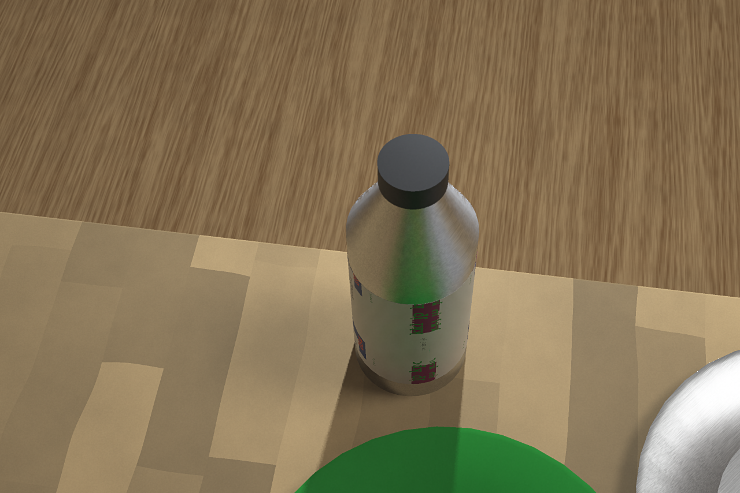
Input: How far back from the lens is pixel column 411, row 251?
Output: 45.6 cm.
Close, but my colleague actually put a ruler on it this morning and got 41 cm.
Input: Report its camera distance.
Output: 41 cm.
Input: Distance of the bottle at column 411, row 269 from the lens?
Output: 41.4 cm.
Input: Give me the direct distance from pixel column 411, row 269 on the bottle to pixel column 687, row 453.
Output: 16.3 cm.
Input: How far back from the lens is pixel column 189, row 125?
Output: 158.9 cm.
